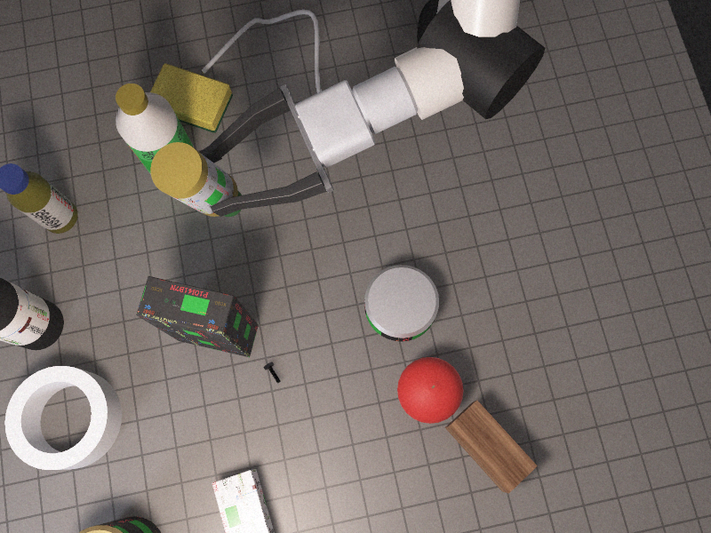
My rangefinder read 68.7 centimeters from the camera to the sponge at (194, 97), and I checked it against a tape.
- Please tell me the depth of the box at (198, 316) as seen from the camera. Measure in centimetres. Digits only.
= 52.7
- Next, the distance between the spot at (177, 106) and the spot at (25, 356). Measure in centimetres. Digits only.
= 26.8
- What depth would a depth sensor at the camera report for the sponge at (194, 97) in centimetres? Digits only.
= 68.7
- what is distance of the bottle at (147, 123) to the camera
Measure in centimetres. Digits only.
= 58.8
